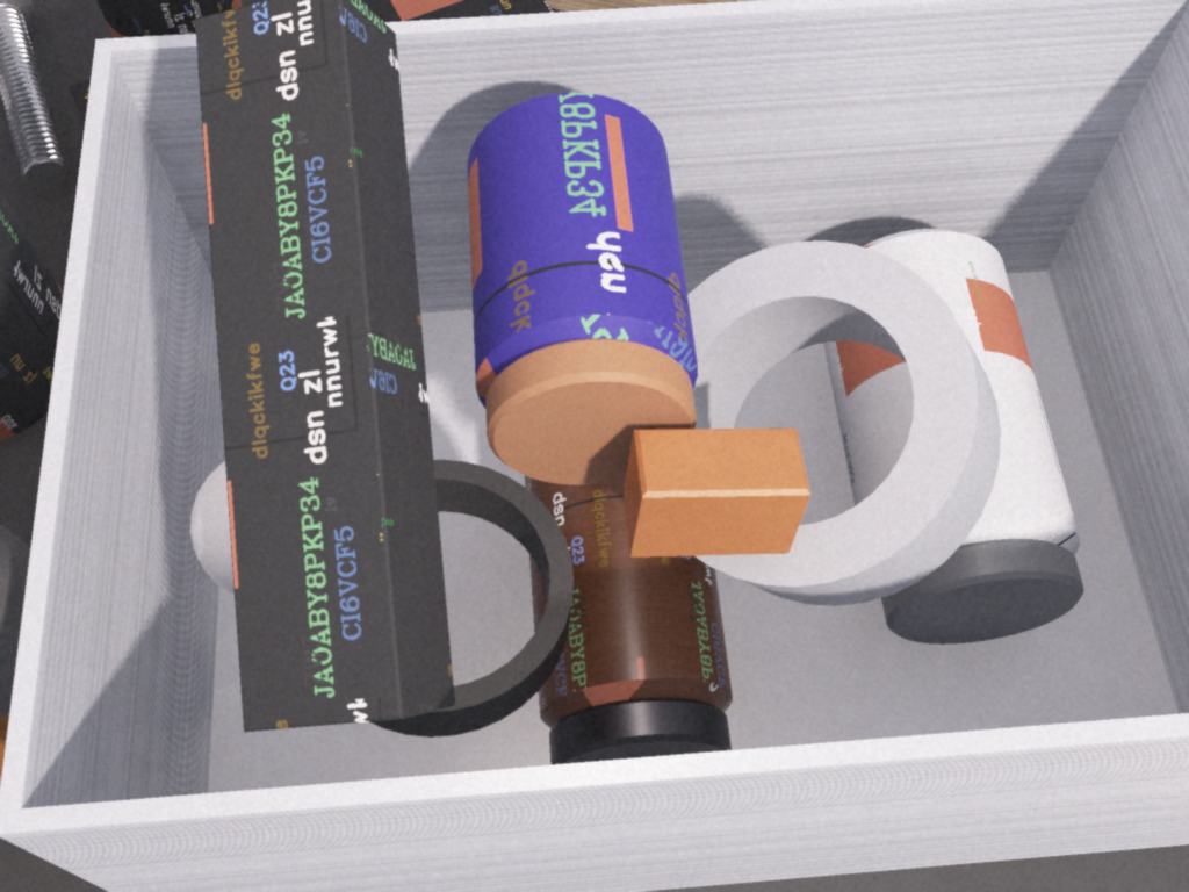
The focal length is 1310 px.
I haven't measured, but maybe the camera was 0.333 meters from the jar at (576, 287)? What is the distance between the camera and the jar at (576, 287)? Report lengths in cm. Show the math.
Actual span ≈ 6.6 cm
Edges: (473, 293), (685, 284)
Span in pixels = √((685 − 473)² + (293 − 284)²) = 212 px
Distance = focal length × actual span / span in pixels = 1310 × 6.6 / 212 = 40.8 cm
